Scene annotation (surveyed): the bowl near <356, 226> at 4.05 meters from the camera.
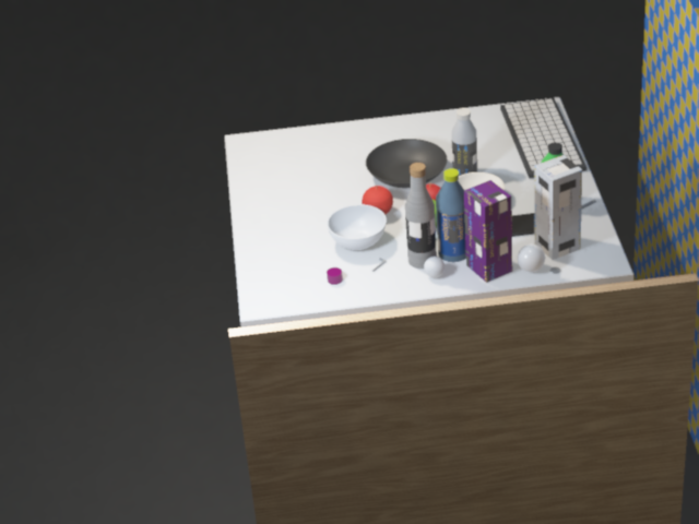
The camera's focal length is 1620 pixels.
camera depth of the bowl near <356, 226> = 4.05 meters
